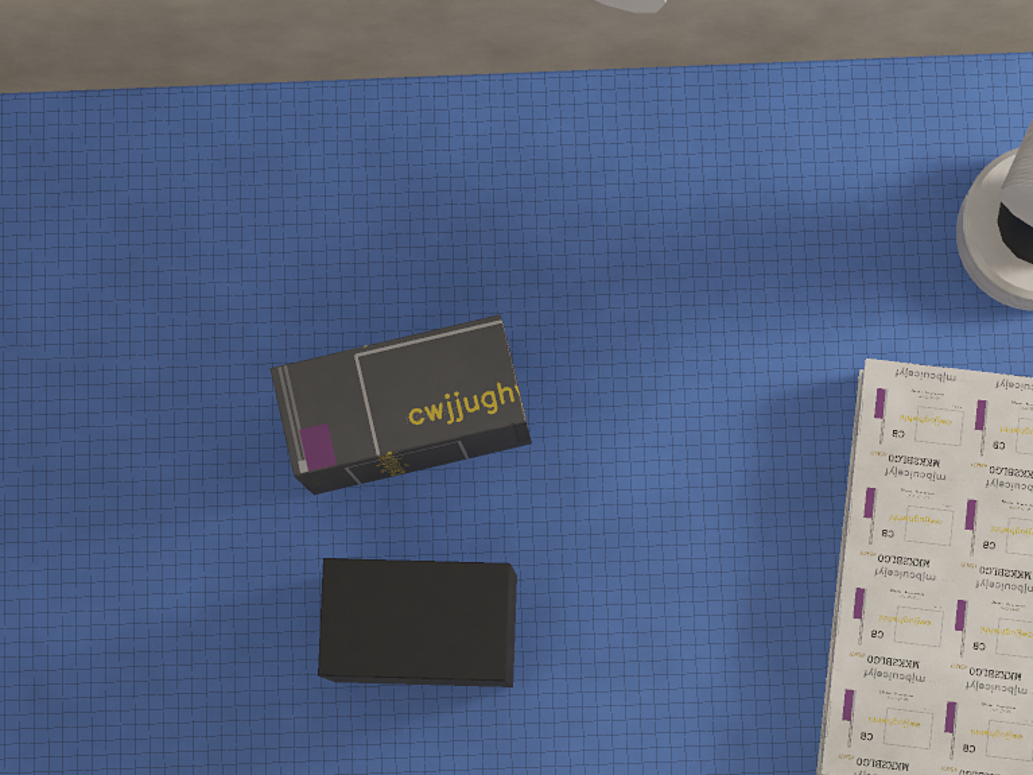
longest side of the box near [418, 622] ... 10.6 centimetres
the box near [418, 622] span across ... 6.7 centimetres
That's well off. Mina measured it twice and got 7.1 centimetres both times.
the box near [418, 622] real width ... 7.1 centimetres
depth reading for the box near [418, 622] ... 127.6 centimetres
